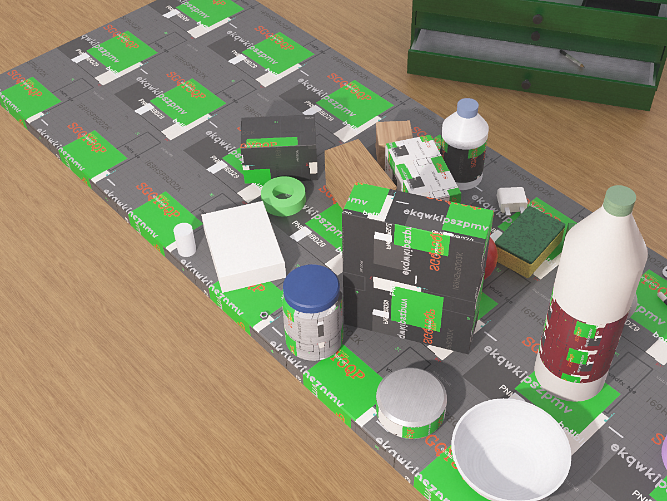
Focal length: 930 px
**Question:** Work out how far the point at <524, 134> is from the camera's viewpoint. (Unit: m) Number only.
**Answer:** 2.691

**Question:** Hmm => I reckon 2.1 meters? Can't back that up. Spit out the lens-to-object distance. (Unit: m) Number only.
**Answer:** 2.691

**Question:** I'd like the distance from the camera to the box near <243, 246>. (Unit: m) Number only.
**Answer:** 1.283

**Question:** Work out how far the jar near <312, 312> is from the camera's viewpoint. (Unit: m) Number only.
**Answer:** 1.116

